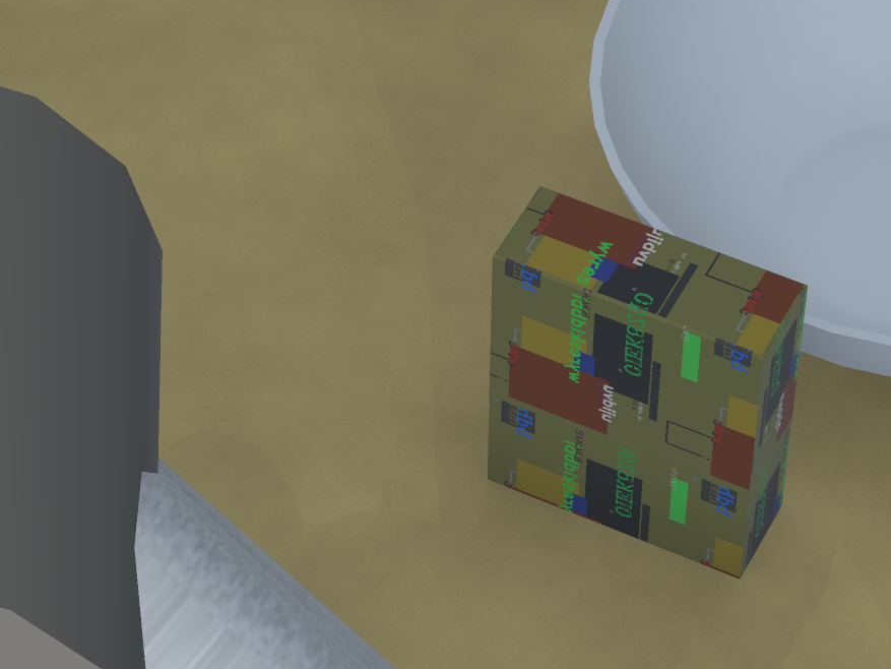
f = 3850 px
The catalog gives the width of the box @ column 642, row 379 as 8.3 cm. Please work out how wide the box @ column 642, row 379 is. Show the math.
True span = 8.3 cm (given)
There's nothing to calculate: the width is 8.3 cm.
